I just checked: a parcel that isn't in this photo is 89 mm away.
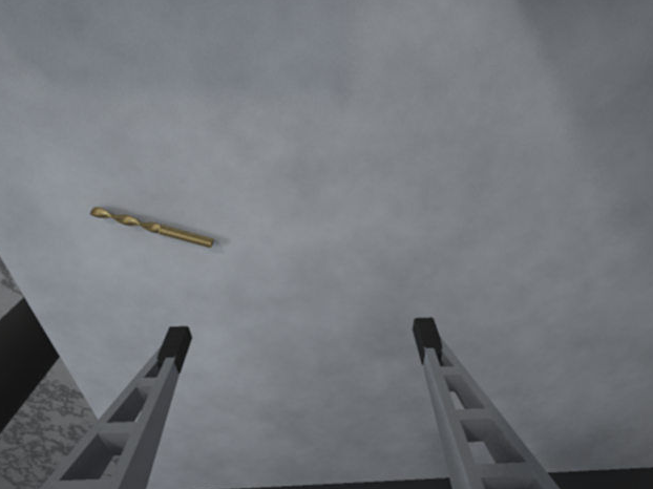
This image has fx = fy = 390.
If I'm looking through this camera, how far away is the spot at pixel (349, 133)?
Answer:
approximately 230 mm
